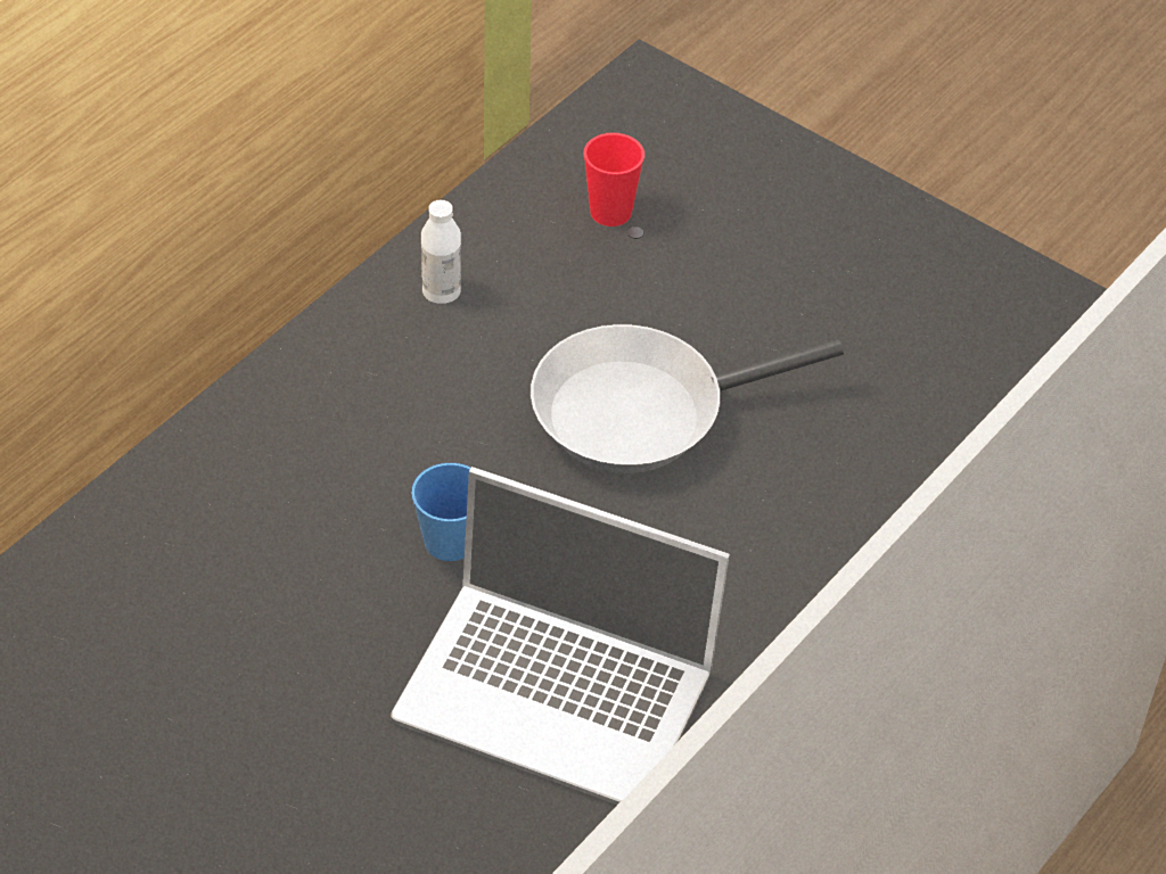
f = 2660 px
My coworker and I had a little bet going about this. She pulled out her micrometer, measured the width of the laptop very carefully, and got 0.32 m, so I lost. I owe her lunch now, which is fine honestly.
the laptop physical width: 0.32 m
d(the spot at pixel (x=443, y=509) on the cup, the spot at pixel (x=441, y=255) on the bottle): 0.39 m
